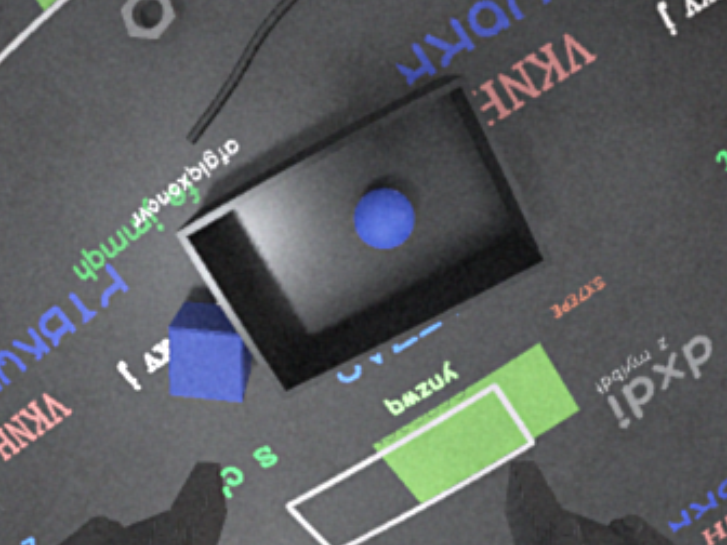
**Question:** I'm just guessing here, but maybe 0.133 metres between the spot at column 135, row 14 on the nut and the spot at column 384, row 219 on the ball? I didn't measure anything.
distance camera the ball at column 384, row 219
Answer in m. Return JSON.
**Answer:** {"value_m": 0.314}

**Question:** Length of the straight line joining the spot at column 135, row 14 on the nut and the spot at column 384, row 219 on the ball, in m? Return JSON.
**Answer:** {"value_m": 0.166}

